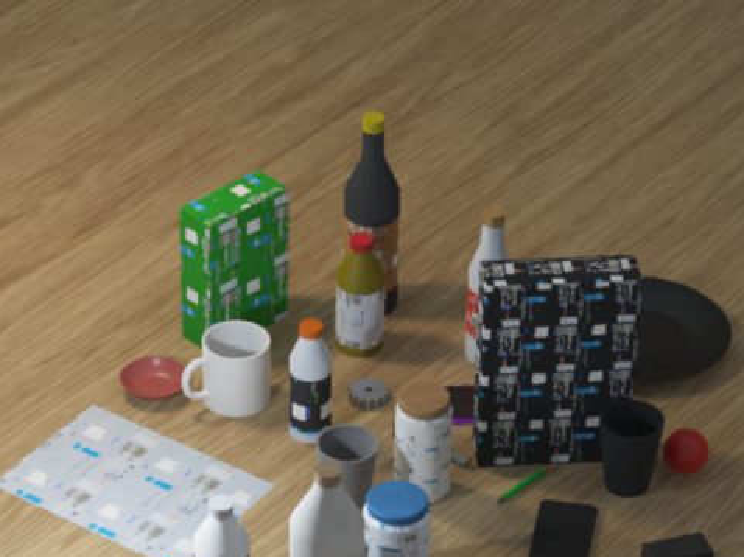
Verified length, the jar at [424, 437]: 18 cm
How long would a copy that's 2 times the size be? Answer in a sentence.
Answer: That would be 36 cm.
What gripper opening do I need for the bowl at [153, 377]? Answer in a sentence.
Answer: Width-wise, the bowl at [153, 377] comes in at 11 cm.
